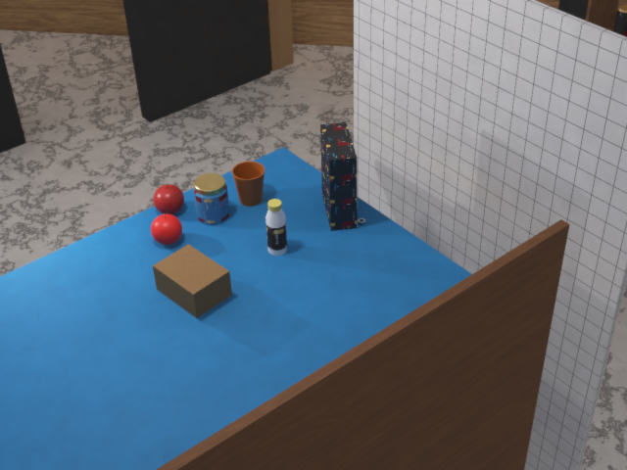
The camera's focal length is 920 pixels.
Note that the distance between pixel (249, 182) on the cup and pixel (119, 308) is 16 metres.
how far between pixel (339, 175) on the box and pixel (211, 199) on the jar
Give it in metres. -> 0.31 metres
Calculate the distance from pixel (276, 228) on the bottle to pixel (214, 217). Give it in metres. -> 0.2 metres
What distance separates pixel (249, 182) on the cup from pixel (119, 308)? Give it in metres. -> Roughly 0.44 metres. The 16 metres figure must have the wrong number or unit.
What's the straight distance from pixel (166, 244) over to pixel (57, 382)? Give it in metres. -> 0.44 metres
